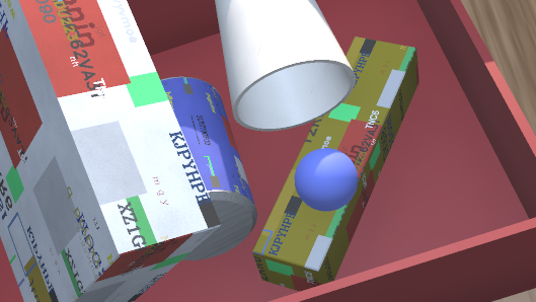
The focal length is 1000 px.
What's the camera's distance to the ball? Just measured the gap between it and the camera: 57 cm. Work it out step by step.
Distance from the camera = 57.0 cm (as stated)
Answer: 57.0 cm
